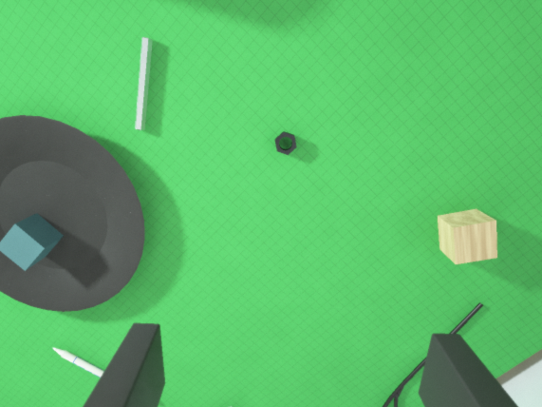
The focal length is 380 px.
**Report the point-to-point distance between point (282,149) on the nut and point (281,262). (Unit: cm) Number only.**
12.4

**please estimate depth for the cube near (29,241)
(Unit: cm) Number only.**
36.8

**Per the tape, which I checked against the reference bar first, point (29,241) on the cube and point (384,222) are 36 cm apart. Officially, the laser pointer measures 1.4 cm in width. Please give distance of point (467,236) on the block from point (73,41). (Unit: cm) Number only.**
40.9

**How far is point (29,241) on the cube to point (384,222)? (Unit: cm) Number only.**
36

